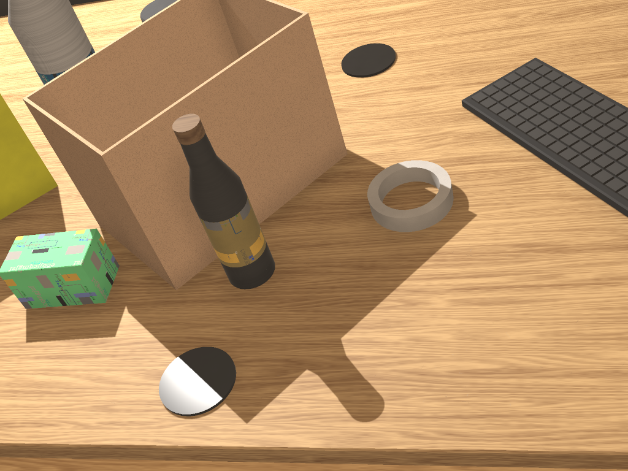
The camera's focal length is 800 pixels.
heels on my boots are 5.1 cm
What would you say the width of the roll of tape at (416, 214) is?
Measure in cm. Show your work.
Distance ≈ 97.0 cm
Opposite edges: (369, 203), (452, 189)
Size in pixels = √((452 − 369)² + (203 − 189)²) = 84 px
Actual size = distance × size in pixels ÷ focal length = 97.0 × 84 ÷ 800 = 10.2 cm
